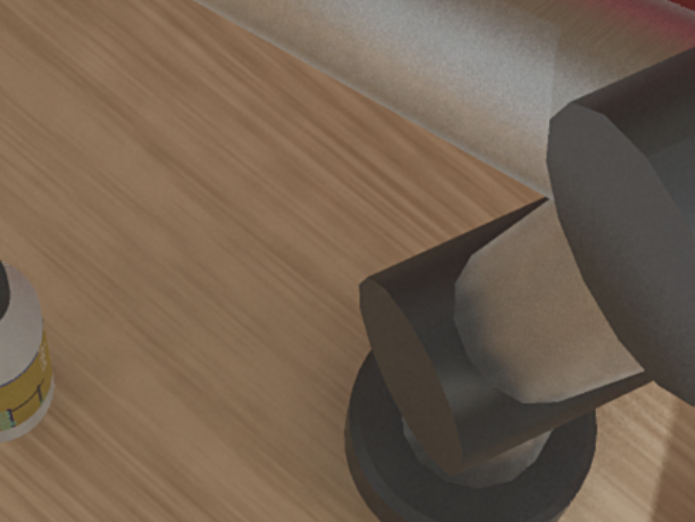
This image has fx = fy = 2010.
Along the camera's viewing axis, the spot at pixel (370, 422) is 78.9 centimeters out.
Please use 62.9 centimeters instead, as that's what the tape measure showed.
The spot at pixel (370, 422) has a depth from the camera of 62.9 centimeters.
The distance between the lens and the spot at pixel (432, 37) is 40.8 centimeters.
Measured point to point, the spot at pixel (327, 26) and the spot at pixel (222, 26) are 27.9 centimeters apart.
